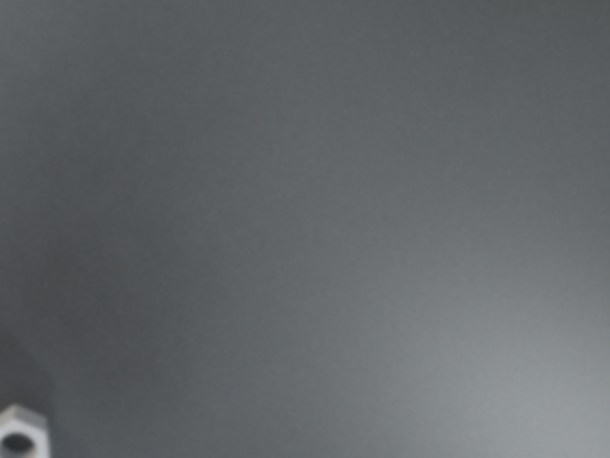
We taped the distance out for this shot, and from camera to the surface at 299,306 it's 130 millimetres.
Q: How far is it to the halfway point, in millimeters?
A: 65 millimetres
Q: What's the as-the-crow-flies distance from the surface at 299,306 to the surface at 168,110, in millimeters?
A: about 38 millimetres
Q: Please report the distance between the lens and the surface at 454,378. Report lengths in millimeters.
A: about 140 millimetres
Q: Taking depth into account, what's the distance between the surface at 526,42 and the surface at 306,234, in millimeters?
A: about 43 millimetres
